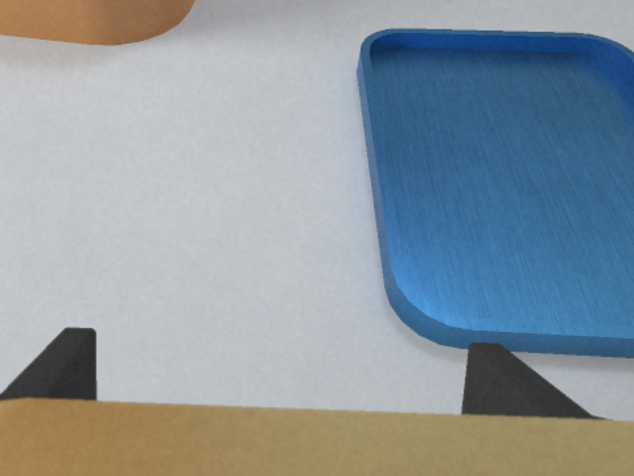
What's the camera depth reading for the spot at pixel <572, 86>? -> around 0.264 meters
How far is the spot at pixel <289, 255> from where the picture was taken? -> around 0.194 meters
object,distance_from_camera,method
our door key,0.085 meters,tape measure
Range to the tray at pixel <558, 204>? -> around 0.218 meters
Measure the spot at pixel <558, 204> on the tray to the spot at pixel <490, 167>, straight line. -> around 0.026 meters
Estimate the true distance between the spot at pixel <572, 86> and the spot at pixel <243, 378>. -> around 0.193 meters
